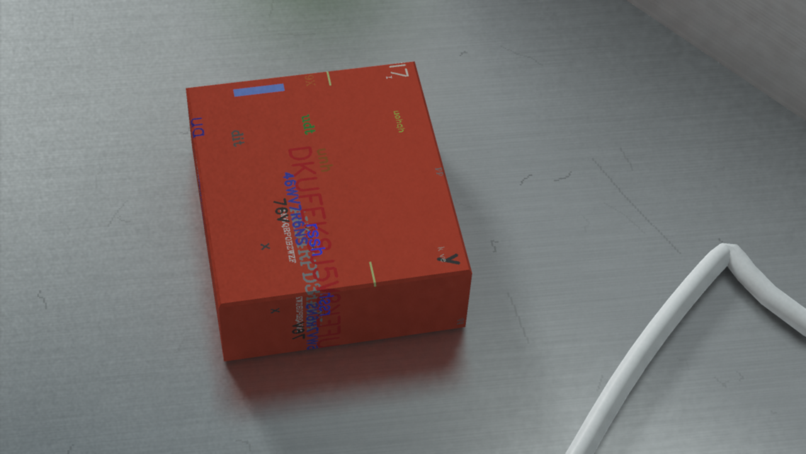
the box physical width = 2.8in.
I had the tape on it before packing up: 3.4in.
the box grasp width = 3.4in.
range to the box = 21.3in.
